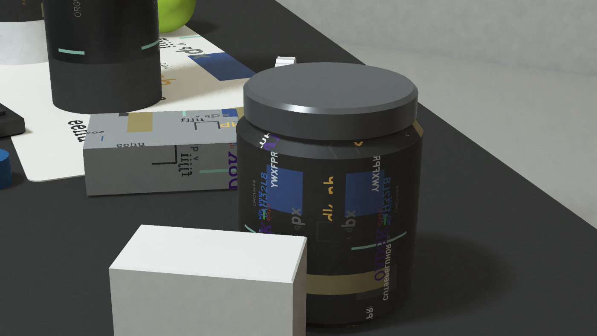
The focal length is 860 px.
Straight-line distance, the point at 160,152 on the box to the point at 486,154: 0.227 m.
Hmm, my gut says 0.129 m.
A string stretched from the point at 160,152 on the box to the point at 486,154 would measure 0.227 m.
